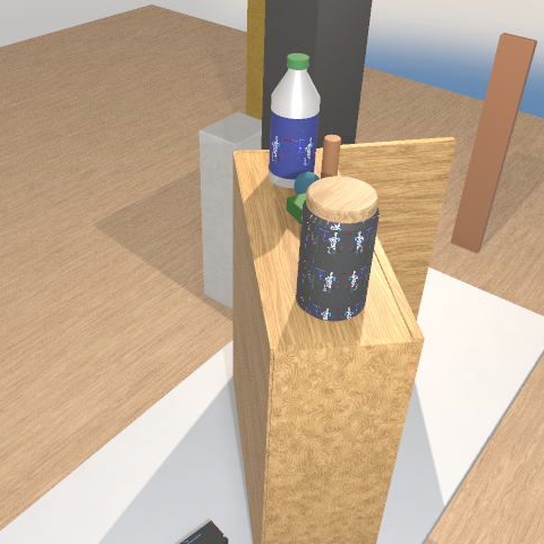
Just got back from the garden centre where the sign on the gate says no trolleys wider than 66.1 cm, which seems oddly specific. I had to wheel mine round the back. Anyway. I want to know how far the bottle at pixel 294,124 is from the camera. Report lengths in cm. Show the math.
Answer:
Actual span ≈ 19.2 cm
Endpoints: (292, 187), (297, 54)
Apparent span = √((297 - 292)² + (187 - 54)²) = 133 px
Focal length ≈ 670 px
Distance = focal length × actual span / apparent span = 670 × 19.2 / 133 = 96.7 cm
